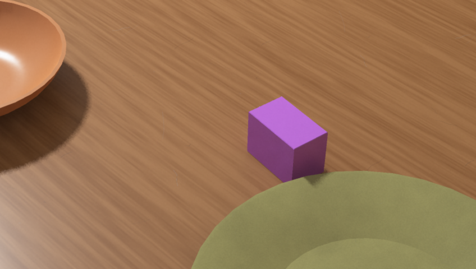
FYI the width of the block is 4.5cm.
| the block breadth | 4.5cm |
